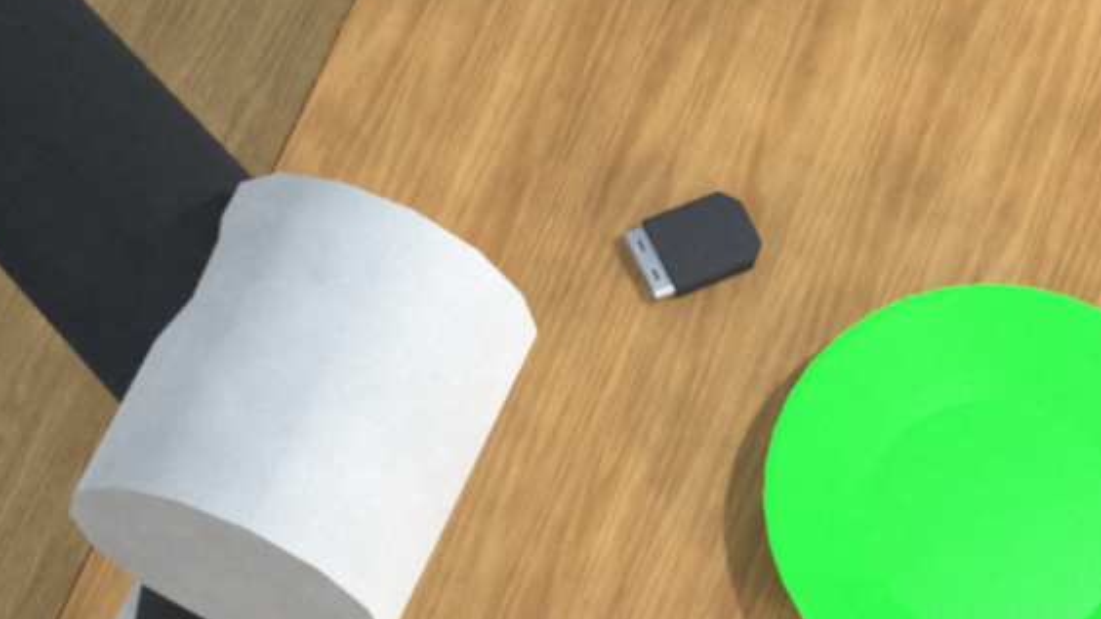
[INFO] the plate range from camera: 1.059 m
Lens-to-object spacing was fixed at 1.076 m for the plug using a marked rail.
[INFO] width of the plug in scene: 0.031 m
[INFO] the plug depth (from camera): 1.076 m
